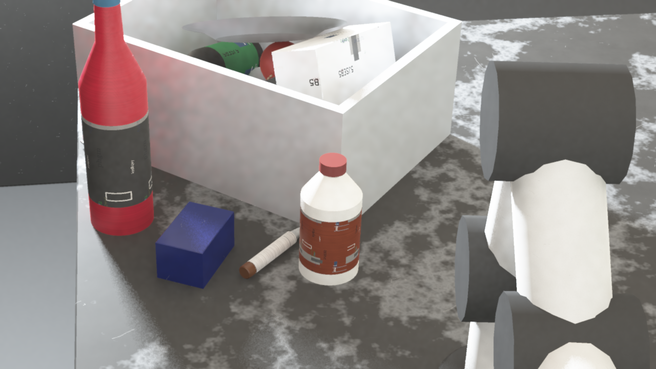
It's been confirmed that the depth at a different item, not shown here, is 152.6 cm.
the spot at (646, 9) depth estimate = 408.7 cm.
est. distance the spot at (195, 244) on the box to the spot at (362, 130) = 23.9 cm.
